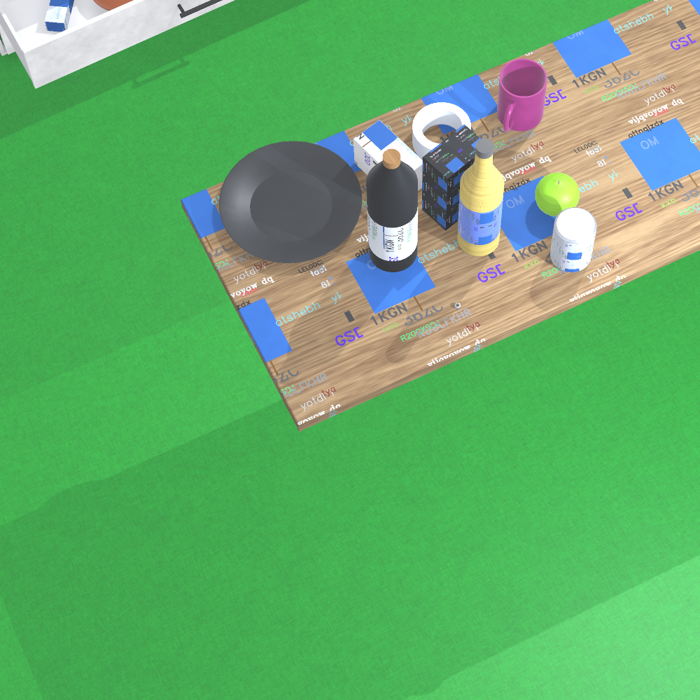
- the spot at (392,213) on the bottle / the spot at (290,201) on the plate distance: 0.31 m
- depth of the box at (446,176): 3.04 m
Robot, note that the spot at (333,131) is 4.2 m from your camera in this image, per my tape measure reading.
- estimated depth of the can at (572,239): 3.11 m
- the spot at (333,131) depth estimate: 4.2 m
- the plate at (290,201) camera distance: 3.29 m
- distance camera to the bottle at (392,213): 3.04 m
